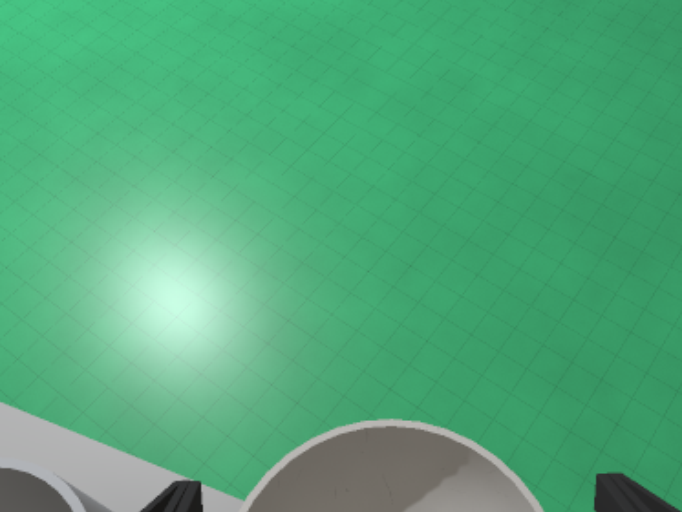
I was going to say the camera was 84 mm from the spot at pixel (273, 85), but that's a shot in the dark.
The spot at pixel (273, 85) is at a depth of 446 mm.
